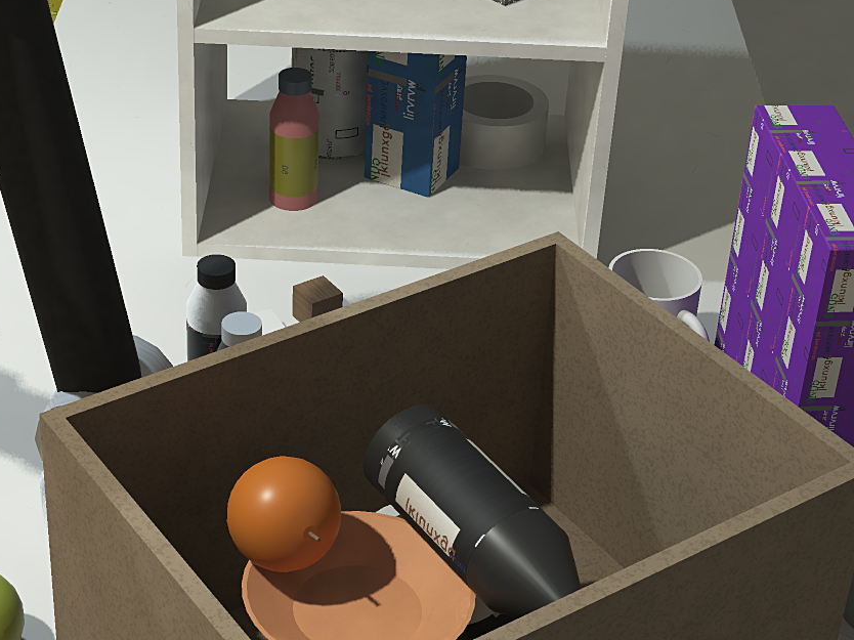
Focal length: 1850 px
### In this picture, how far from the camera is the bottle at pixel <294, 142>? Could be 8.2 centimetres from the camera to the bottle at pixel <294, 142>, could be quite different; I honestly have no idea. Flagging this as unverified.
Approximately 166.6 centimetres.

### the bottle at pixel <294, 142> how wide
Approximately 4.4 centimetres.

